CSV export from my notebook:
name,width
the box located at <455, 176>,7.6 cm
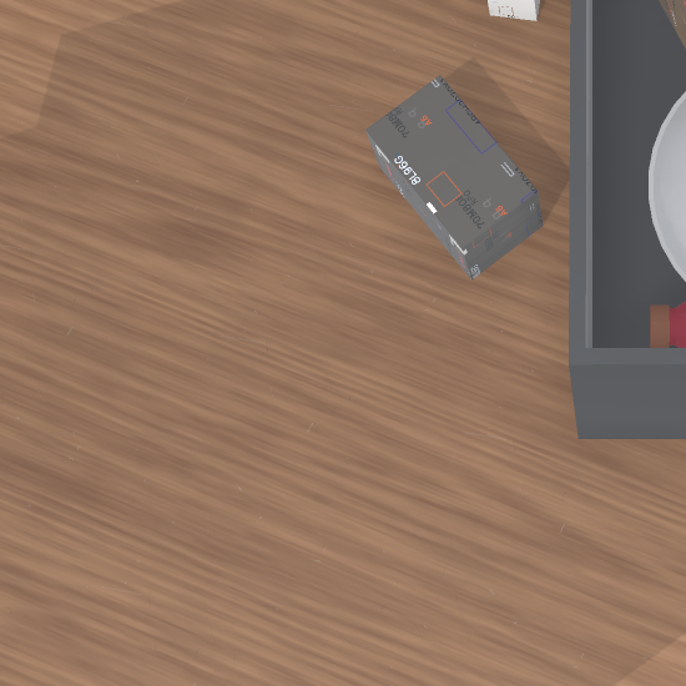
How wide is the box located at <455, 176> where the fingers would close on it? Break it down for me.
True size ≈ 7.6 cm (given)
There's nothing to calculate: the width is 7.6 cm.
